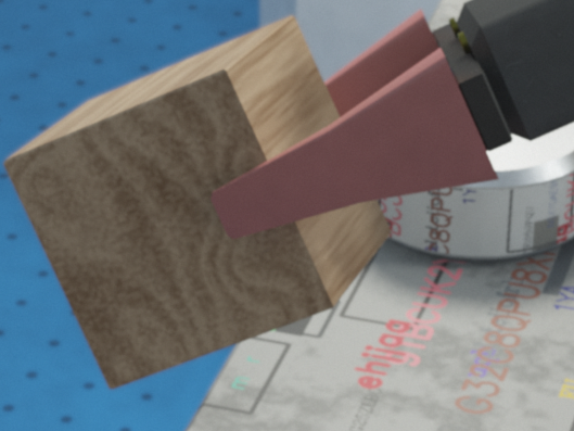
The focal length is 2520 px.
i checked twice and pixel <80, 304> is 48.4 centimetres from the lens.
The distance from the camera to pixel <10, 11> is 267.2 centimetres.
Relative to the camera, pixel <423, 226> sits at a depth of 71.8 centimetres.
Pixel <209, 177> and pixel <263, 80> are 2.3 centimetres apart.
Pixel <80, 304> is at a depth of 48.4 centimetres.
